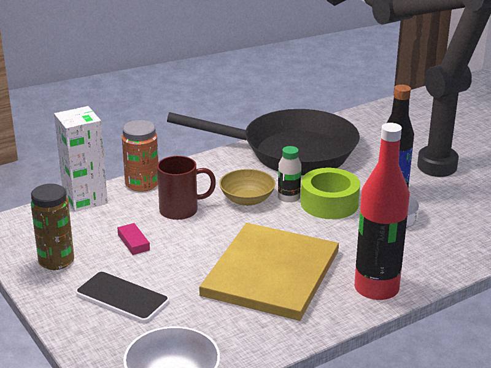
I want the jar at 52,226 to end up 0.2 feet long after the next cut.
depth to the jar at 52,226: 5.1 feet
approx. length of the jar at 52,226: 0.5 feet
